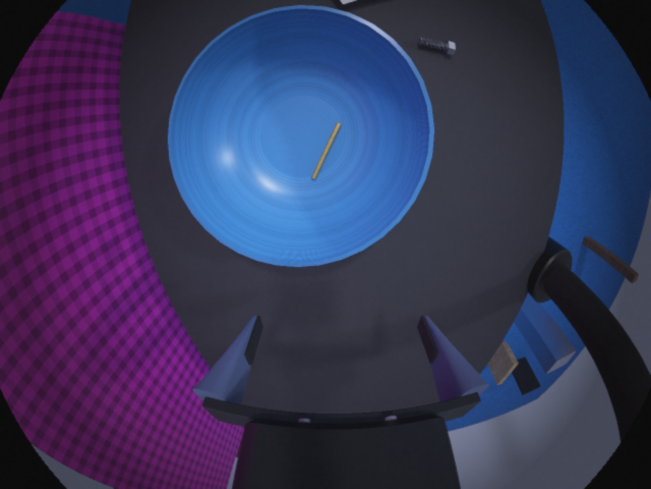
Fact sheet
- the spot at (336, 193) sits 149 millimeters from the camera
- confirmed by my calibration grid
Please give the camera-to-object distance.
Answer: 149 millimeters.
